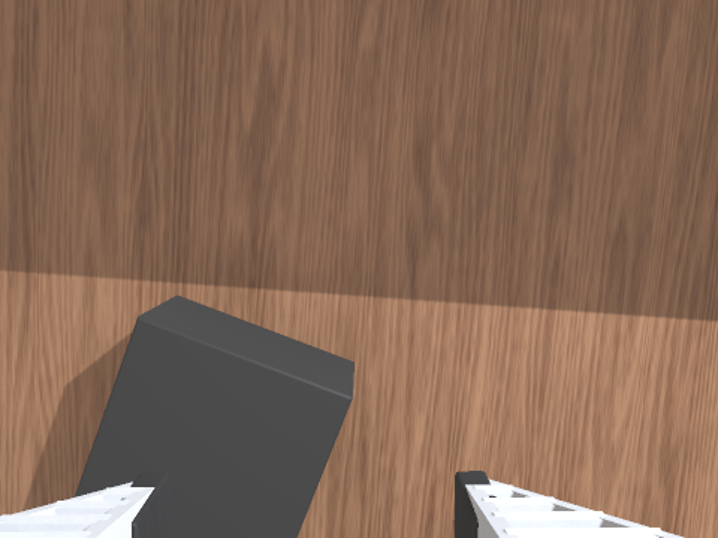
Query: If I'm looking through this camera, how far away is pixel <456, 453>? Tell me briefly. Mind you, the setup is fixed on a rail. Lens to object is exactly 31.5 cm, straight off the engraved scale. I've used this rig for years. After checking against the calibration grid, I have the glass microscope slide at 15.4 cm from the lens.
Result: The camera is 31.5 cm from pixel <456, 453>.
